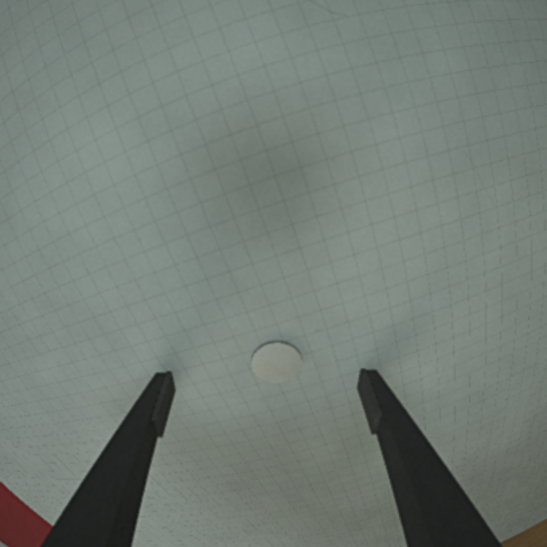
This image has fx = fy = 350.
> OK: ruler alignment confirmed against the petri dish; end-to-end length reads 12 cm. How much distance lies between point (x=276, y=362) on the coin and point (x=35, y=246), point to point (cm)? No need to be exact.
Somewhere around 11 cm.
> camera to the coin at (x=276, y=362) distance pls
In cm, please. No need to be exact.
Looks like 14 cm.
